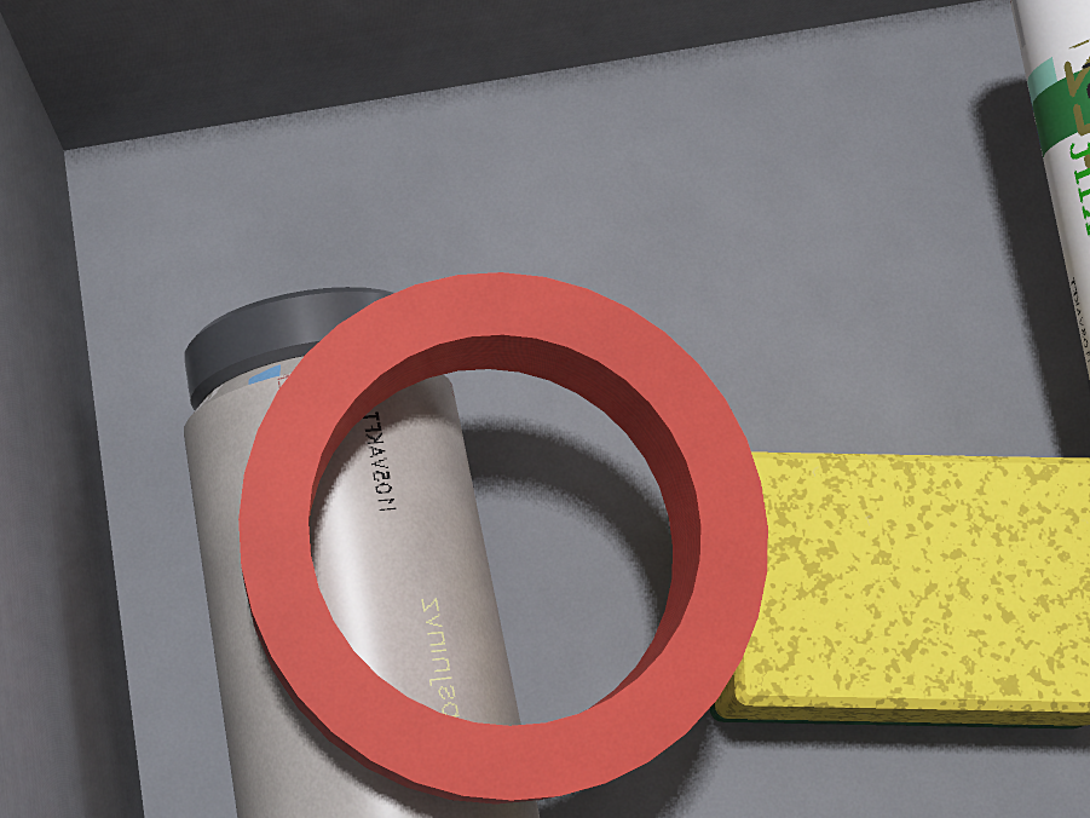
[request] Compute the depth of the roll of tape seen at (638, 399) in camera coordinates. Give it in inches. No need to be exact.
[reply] Approximately 13 inches.
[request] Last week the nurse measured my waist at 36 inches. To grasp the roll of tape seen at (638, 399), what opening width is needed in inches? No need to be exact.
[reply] Approximately 4 inches.
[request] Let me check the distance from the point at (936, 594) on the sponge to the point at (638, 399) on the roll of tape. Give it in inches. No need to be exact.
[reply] Approximately 4 inches.
